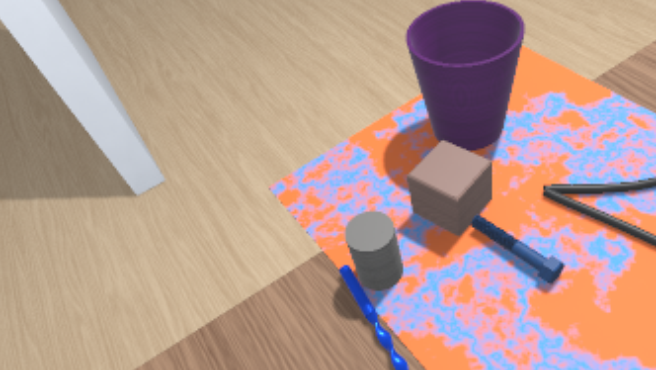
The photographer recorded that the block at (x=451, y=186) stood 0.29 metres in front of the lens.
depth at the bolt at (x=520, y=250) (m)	0.281
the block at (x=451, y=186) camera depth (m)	0.29
